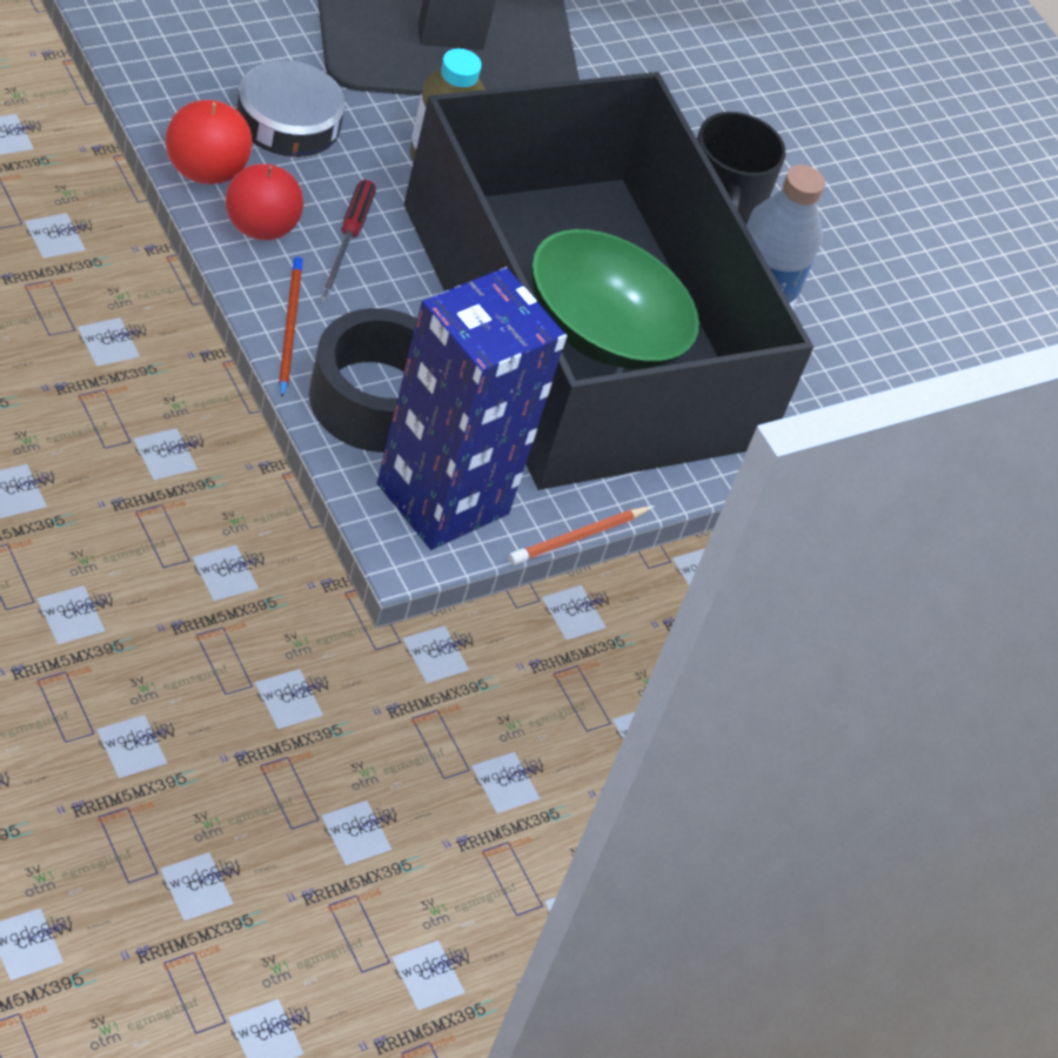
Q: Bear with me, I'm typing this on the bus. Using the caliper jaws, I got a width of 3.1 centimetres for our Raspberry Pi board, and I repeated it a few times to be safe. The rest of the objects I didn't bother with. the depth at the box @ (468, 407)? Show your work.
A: Physical size ≈ 10.0 cm
Opposite edges: (400, 387), (535, 430)
Apparent size = sqrt((535 - 400)^2 + (430 - 387)^2) = 142 px
Focal length ≈ 2410 px
Distance = focal length * physical size / apparent size = 2410 * 10.0 / 142 = 169.7 cm
